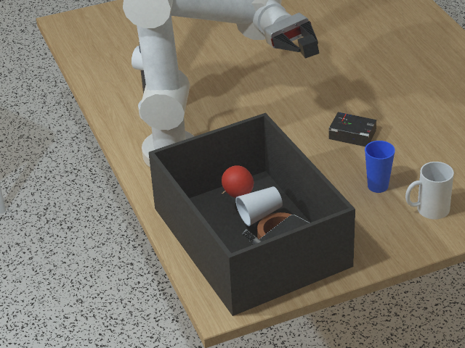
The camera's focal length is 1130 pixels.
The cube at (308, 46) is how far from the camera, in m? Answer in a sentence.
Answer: The camera is separated from the cube at (308, 46) by 2.58 m.
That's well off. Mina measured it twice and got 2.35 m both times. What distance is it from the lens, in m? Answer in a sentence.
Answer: Relative to the camera, the cube at (308, 46) sits at a depth of 2.35 m.
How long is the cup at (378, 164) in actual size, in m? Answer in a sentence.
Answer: The overall length of the cup at (378, 164) works out to 0.11 m.
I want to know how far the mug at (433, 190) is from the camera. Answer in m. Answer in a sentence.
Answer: The camera is separated from the mug at (433, 190) by 2.35 m.
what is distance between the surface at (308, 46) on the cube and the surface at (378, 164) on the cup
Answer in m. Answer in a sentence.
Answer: The distance from the surface at (308, 46) on the cube to the surface at (378, 164) on the cup is 0.29 m.
